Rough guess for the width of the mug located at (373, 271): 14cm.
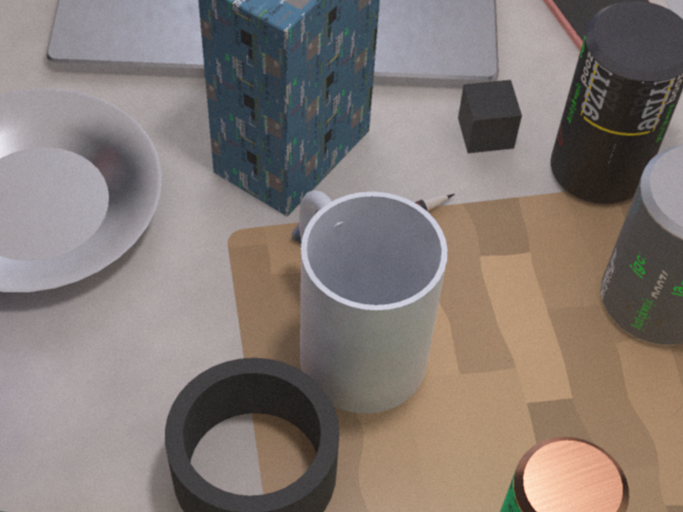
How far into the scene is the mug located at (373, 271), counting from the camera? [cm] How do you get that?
Actual span ~ 7.5 cm
Endpoints: (301, 302), (438, 302)
Span in the image = 438 - 301 = 137 px
Focal length ~ 1190 px
Depth = focal length * actual span / span in the image = 1190 * 7.5 / 137 = 65.1 cm
